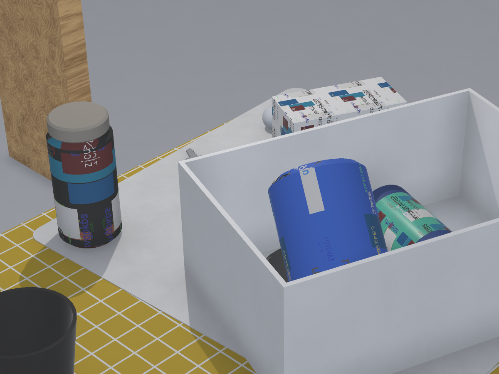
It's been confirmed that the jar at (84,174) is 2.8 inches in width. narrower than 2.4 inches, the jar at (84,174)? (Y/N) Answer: N.
